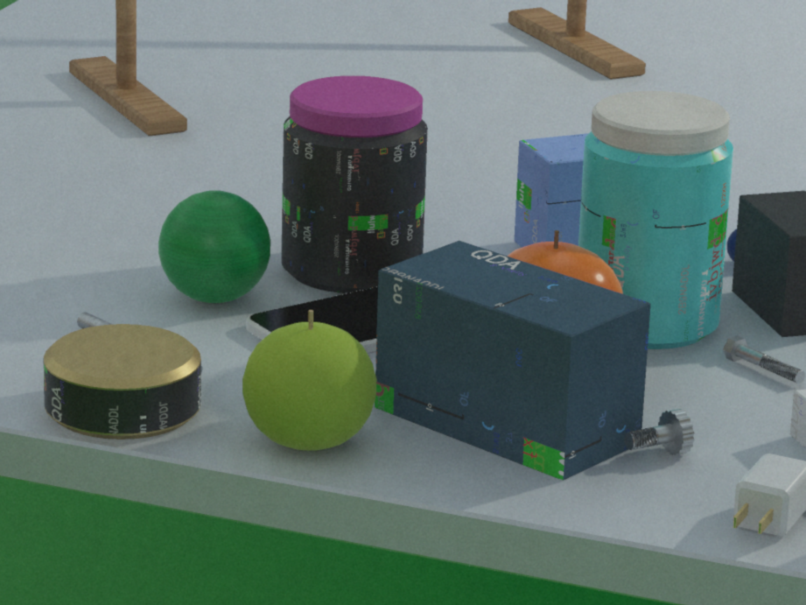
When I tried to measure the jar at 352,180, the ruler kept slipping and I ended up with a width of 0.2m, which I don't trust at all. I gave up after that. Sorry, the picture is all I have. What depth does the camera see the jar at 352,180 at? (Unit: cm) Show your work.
Actual size ≈ 8.4 cm
Edge pixels: (283, 181), (425, 187)
Size in pixels = sqrt((425 - 283)^2 + (187 - 181)^2) = 142 px
Focal length ≈ 2860 px
Depth = focal length * actual size / size in pixels = 2860 * 8.4 / 142 = 169.2 cm
